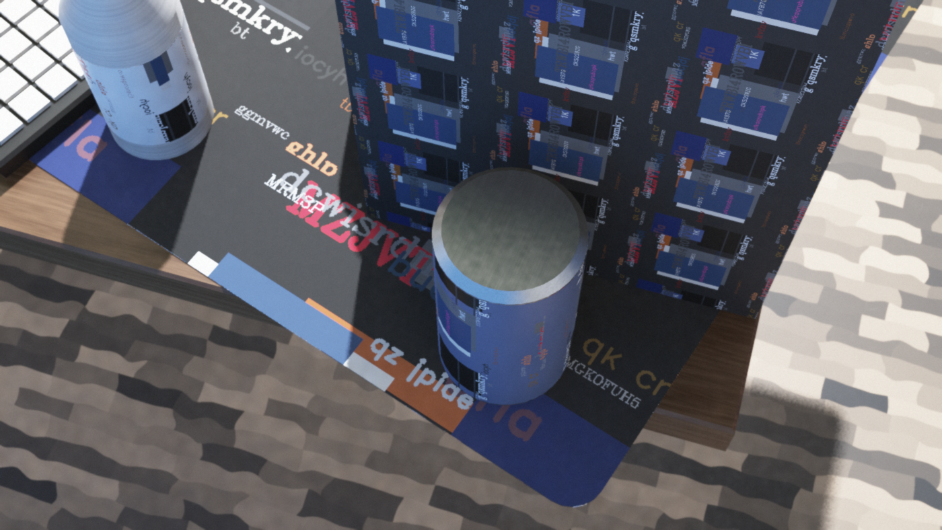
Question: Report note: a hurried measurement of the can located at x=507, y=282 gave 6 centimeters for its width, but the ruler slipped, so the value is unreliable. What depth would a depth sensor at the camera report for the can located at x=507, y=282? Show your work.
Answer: True size ~ 6.2 cm
Edge pixels: (435, 286), (581, 286)
Size in the image = 581 - 435 = 146 px
Focal length ~ 1250 px
Distance from the camera = focal length * true size / size in the image = 1250 * 6.2 / 146 = 53.1 cm
